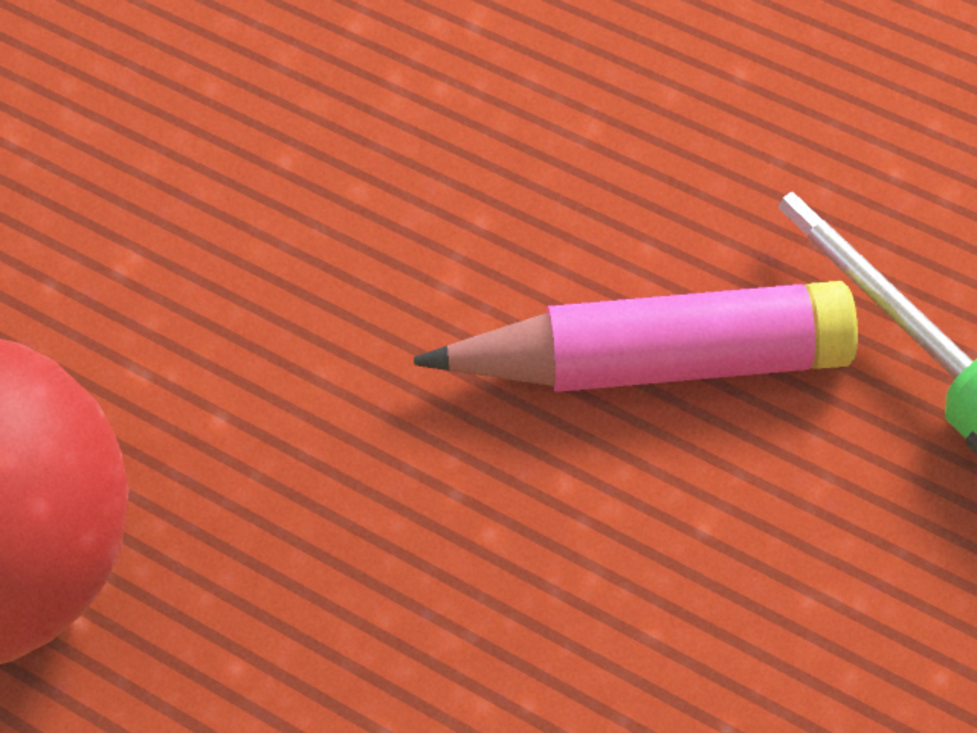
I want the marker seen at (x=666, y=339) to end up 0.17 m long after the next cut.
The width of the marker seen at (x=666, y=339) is 0.017 m.
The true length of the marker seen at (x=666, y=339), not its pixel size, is 0.091 m.
